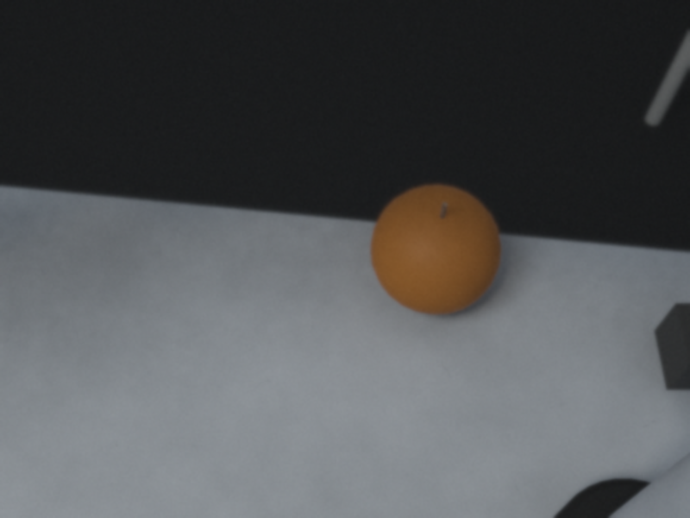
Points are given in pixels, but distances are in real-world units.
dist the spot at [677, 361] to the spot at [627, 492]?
~7.9 cm
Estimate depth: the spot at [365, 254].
~44.1 cm
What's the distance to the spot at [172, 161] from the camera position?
~146.6 cm
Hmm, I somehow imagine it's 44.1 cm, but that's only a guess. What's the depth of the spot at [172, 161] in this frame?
~146.6 cm
